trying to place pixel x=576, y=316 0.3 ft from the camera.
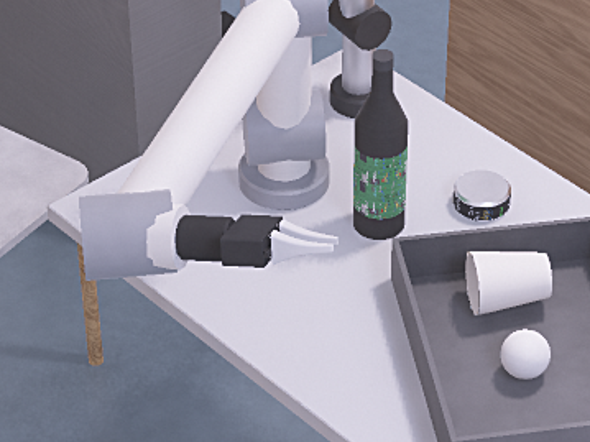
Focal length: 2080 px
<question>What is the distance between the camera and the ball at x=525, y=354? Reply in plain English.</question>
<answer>9 ft, roughly.</answer>
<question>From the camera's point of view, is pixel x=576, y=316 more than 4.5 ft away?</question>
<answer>yes</answer>
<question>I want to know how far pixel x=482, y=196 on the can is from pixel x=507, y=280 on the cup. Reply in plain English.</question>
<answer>The distance is about 0.8 ft.</answer>
